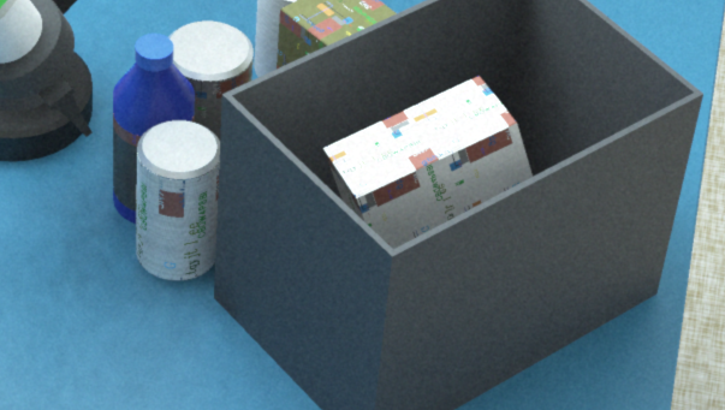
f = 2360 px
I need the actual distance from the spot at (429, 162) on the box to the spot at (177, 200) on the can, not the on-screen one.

0.22m

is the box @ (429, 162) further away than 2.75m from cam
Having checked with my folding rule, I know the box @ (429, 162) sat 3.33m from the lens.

yep

